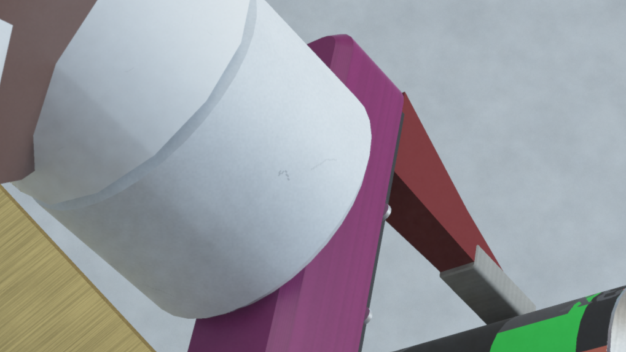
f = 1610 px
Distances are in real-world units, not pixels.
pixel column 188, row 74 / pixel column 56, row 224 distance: 122.8 centimeters.
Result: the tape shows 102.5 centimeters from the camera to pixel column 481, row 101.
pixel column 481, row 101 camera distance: 102.5 centimeters.
